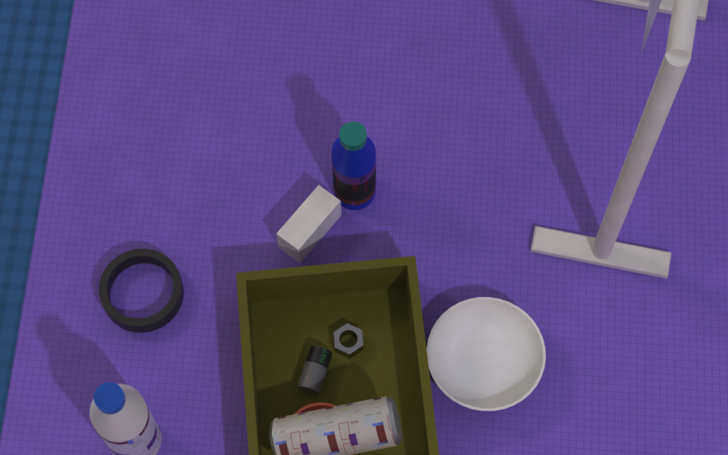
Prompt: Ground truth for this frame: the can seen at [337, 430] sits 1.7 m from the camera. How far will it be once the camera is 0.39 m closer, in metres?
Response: 1.31 m

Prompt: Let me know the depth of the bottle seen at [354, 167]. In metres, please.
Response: 1.81 m

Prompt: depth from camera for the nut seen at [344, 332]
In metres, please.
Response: 1.84 m

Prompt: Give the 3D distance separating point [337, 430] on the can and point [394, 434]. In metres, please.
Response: 0.07 m

